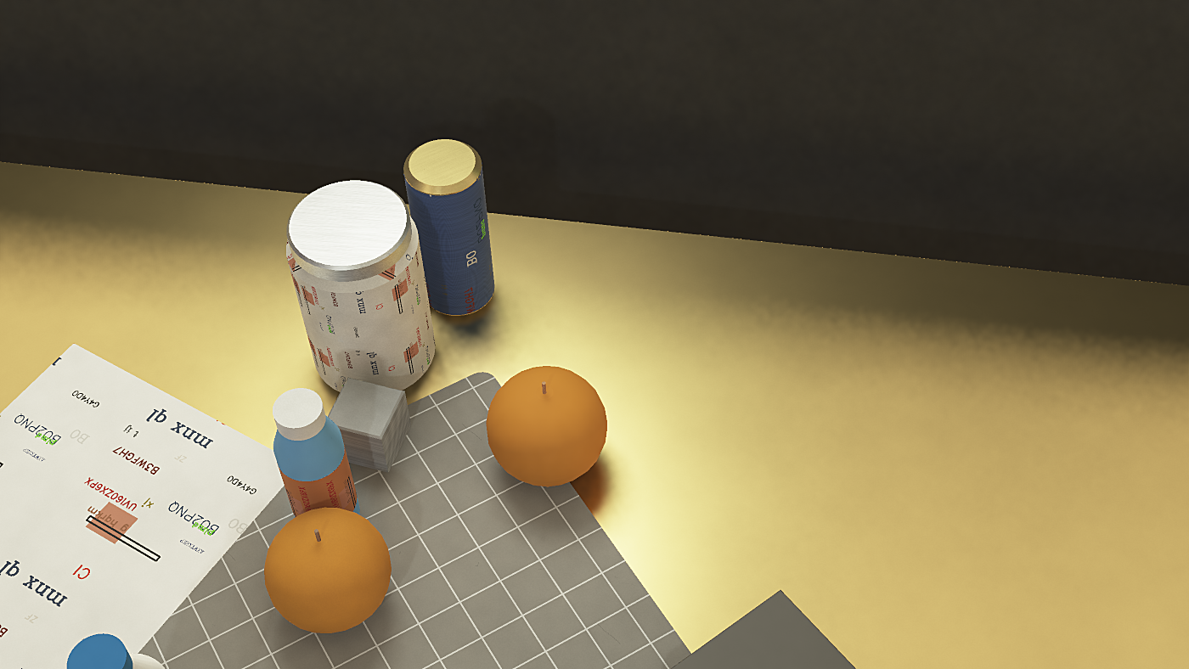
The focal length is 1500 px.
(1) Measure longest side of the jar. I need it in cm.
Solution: 14 cm
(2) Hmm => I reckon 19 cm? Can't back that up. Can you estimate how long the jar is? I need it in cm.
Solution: 14 cm
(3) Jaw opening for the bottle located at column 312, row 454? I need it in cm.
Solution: 4.1 cm
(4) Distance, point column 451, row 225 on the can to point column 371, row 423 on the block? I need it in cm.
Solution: 14.5 cm
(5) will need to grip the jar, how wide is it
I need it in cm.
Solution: 8.4 cm
